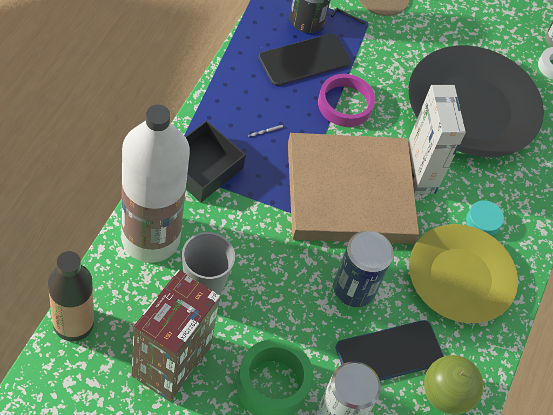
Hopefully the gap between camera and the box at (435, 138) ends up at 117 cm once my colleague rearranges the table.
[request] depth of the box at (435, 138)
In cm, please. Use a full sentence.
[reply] The range from the camera to the box at (435, 138) is 158 cm.
